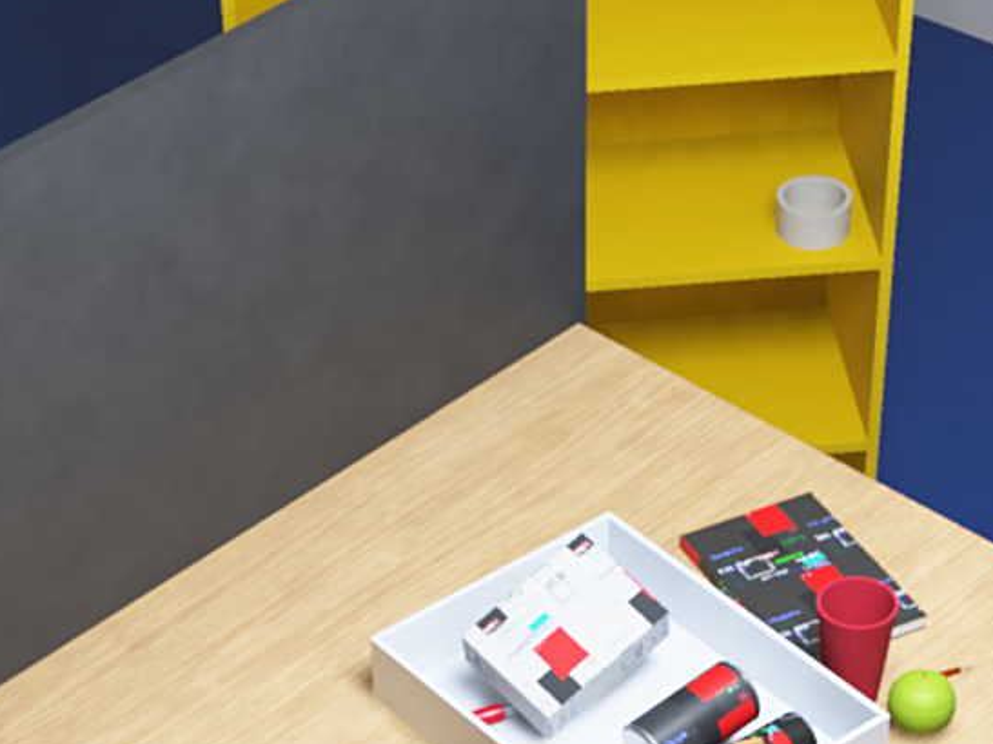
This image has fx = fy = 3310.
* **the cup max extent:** 10 cm
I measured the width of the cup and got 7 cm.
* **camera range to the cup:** 324 cm
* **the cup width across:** 7 cm
